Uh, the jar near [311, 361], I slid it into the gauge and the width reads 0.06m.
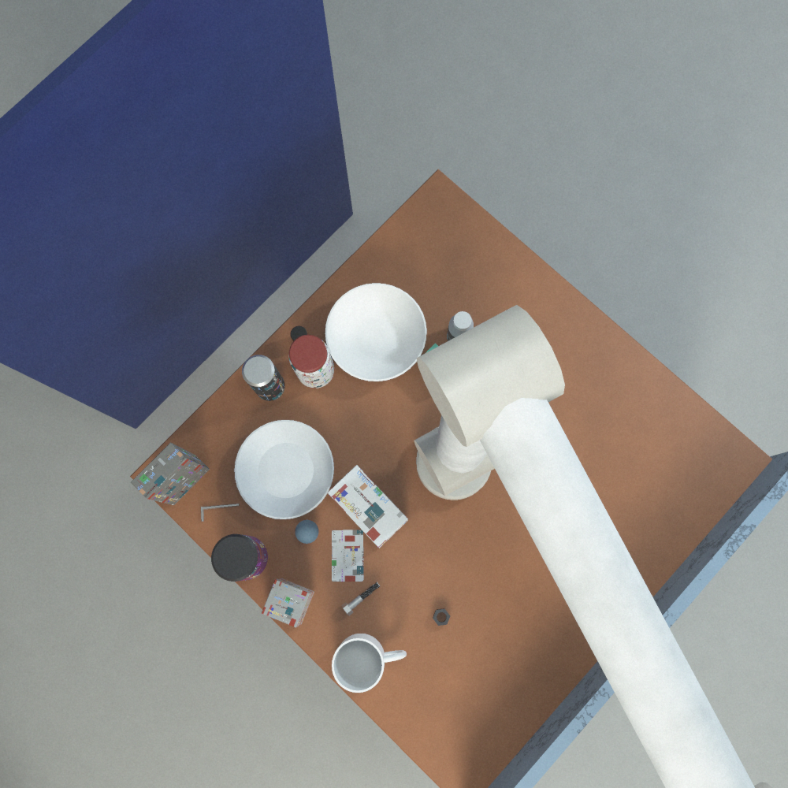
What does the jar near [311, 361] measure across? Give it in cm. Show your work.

Real size ≈ 6.0 cm (as stated)
No estimate is needed, so the answer is 6.0 cm.
